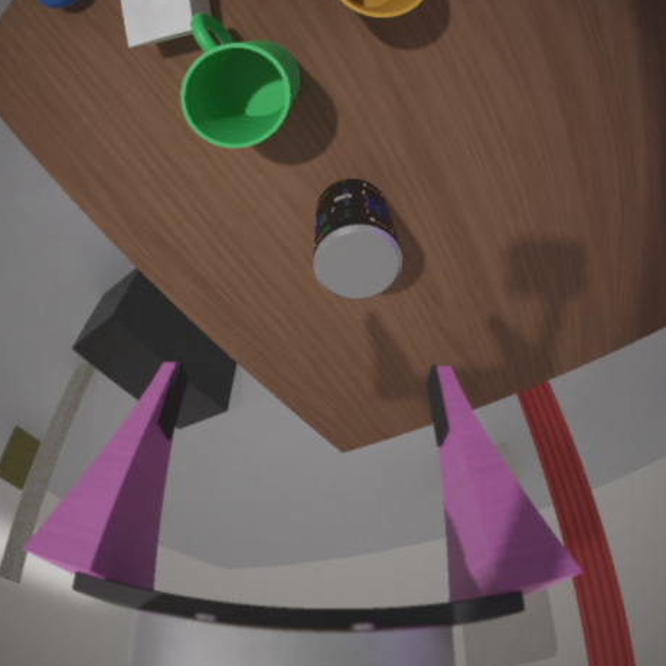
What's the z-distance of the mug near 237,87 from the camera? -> Maybe 29.9 cm.
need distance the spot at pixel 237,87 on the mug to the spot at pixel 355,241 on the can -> My estimate is 18.5 cm.
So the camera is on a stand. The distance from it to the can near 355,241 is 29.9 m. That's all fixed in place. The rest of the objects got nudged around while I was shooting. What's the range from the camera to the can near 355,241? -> It looks closer to 29.9 cm, so I'd double-check that 29.9 m.
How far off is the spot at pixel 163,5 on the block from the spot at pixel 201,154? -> Estimated: 16.2 cm.
